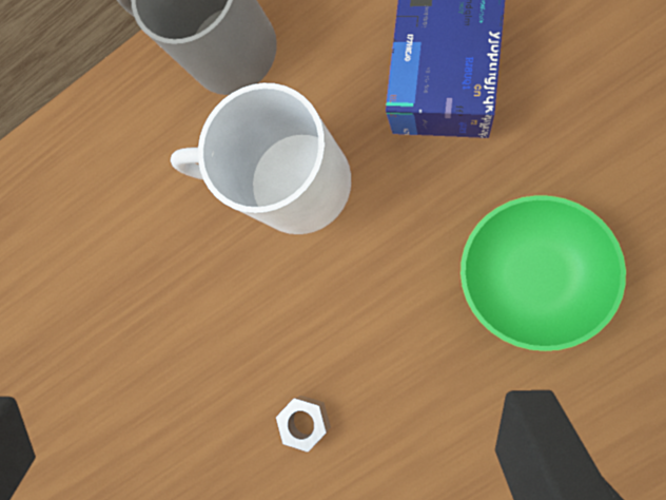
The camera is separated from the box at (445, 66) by 0.342 m.
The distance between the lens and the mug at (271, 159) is 0.408 m.
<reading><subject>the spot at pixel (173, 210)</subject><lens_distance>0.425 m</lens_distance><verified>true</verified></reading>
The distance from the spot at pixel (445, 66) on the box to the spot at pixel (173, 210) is 0.237 m.
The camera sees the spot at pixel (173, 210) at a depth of 0.425 m.
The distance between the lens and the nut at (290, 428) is 0.372 m.
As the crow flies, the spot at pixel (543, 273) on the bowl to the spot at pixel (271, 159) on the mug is 0.217 m.
